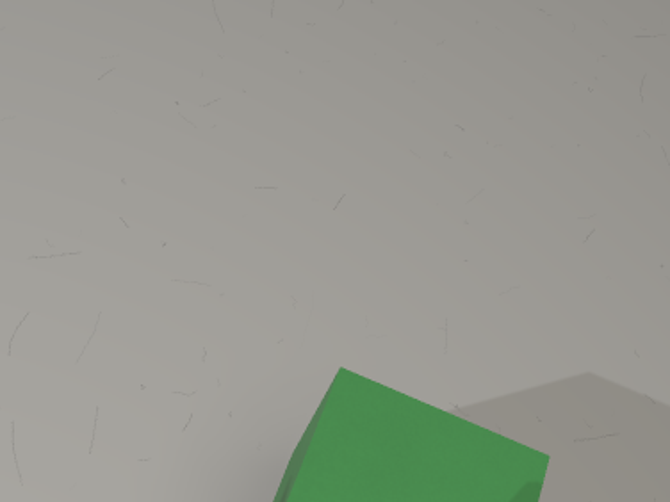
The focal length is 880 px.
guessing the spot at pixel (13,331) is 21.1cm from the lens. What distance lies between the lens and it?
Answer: 27.4cm
